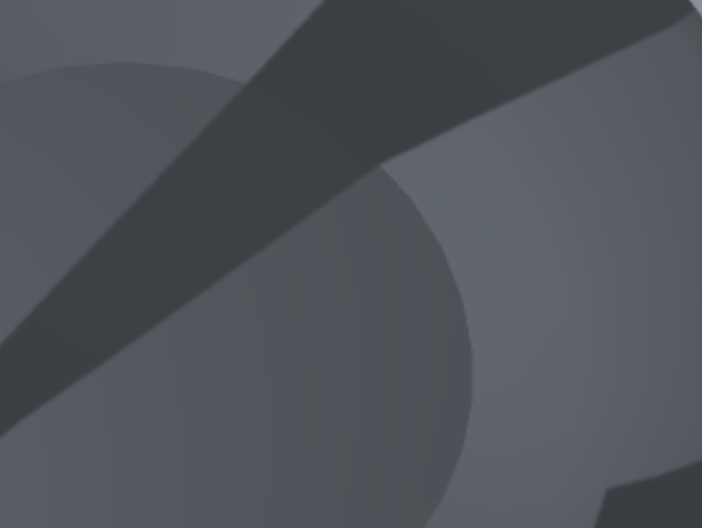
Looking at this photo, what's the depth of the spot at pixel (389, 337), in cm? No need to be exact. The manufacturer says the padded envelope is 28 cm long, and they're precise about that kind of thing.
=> 14 cm
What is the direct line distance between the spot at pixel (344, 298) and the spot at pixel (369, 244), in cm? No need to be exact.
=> 1 cm
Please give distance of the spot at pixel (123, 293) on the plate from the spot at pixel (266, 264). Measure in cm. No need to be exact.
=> 2 cm
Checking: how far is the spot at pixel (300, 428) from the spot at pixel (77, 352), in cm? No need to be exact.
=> 4 cm
